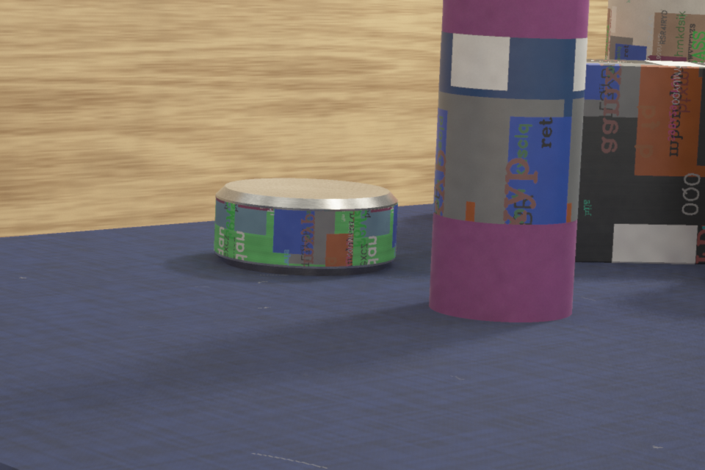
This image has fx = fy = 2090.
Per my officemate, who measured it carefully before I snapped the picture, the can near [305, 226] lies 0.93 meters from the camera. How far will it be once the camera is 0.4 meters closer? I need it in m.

0.53 meters.

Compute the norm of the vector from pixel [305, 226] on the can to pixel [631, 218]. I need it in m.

About 0.175 meters.

